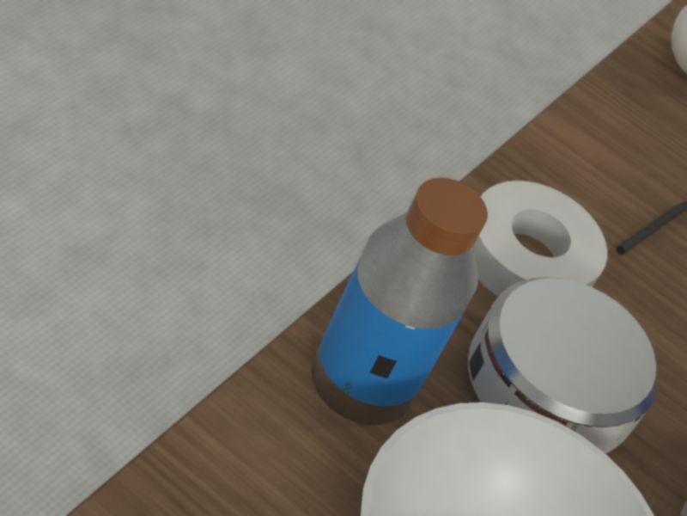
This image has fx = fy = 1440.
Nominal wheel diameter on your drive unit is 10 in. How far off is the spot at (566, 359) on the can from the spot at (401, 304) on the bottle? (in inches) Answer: I get 4.3 in.
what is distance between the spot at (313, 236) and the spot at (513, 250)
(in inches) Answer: approx 46.9 in
